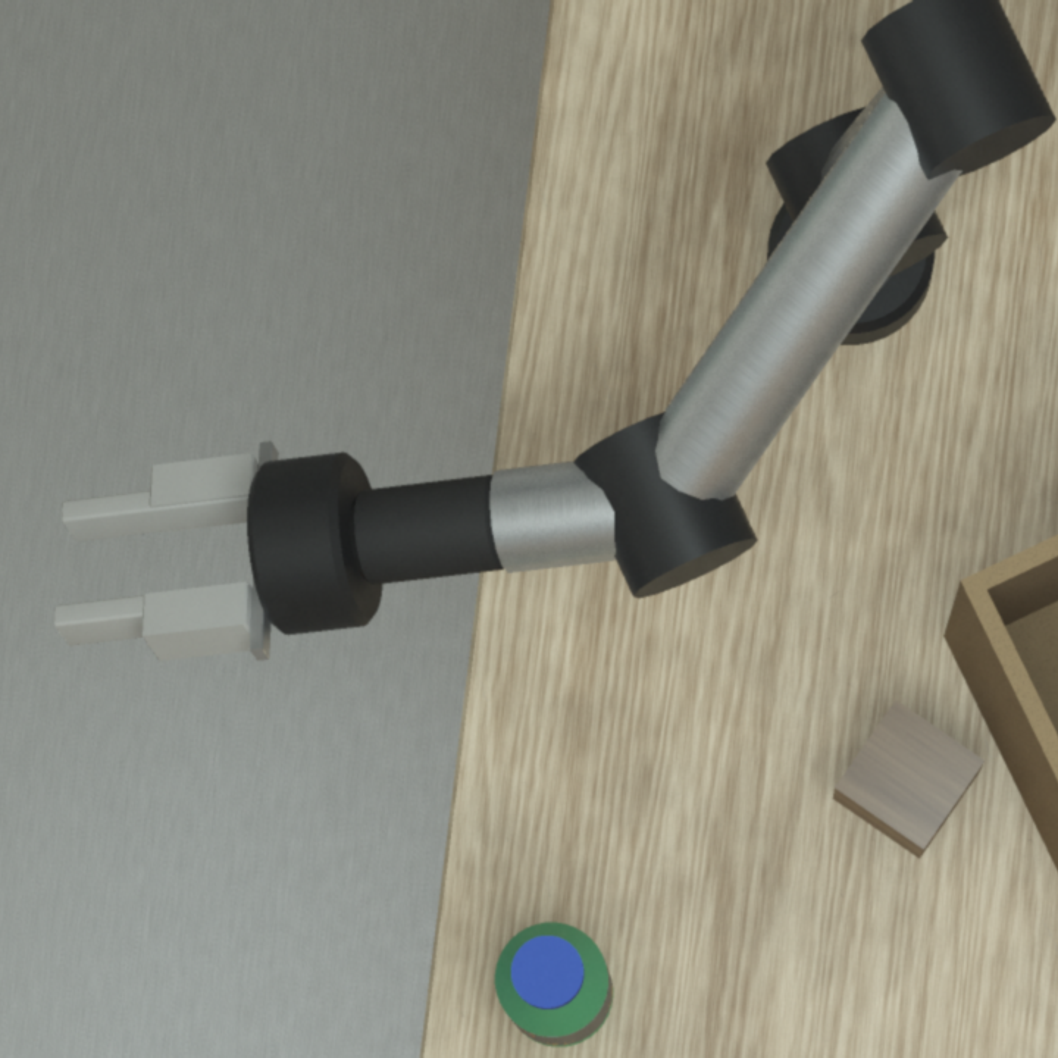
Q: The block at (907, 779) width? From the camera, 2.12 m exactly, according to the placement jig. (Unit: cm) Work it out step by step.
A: Depth ≈ 212.0 cm (from the question)
Edges: (863, 748), (952, 810)
Size in the image = √((952 - 863)² + (810 - 748)²) = 108 px
Focal length ≈ 4860 px
Real size = depth · size in the image / focal length = 212.0 · 108 / 4860 = 4.7 cm
